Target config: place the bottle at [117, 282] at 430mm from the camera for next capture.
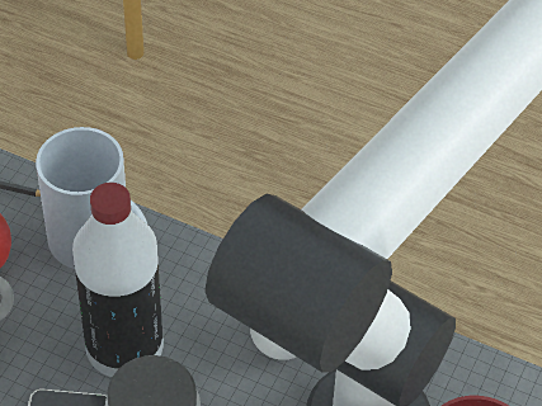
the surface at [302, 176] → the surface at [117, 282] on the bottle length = 1219mm
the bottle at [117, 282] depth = 1193mm
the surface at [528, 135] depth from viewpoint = 2457mm
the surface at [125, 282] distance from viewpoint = 1195mm
